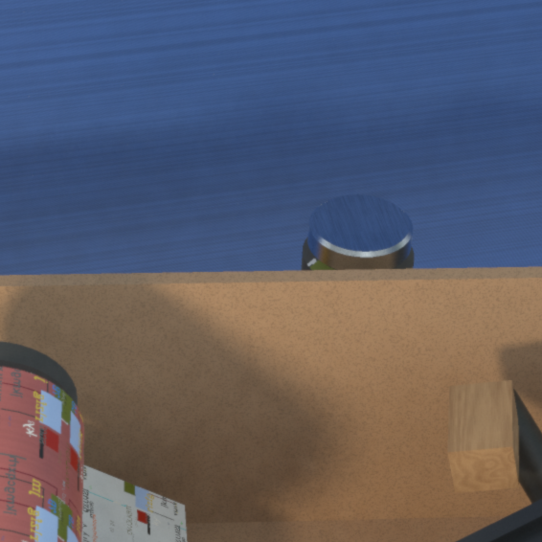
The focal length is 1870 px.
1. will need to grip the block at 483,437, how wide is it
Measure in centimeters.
3.2 cm.
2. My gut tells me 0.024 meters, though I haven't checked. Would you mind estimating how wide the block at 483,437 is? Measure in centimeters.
3.2 cm.
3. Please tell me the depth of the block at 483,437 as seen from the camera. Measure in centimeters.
87.1 cm.
